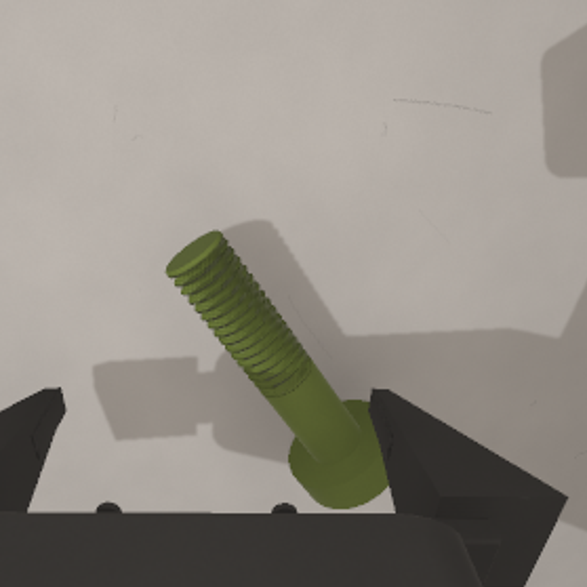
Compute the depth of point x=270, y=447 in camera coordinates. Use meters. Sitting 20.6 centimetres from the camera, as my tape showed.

Depth: 0.206 m.

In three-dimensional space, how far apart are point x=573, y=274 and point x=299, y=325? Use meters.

I get 0.114 m.

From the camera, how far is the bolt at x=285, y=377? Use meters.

That's 0.159 m.

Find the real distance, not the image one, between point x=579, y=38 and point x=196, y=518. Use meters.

I get 0.19 m.

